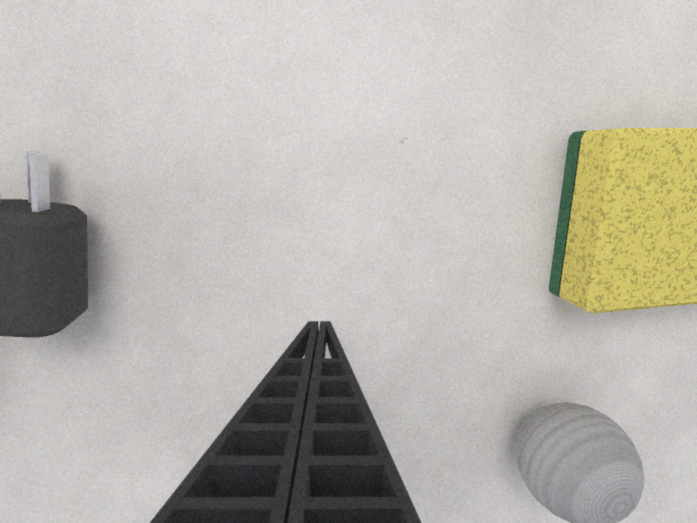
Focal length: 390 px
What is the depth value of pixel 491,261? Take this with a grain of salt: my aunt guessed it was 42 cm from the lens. 16.5 cm
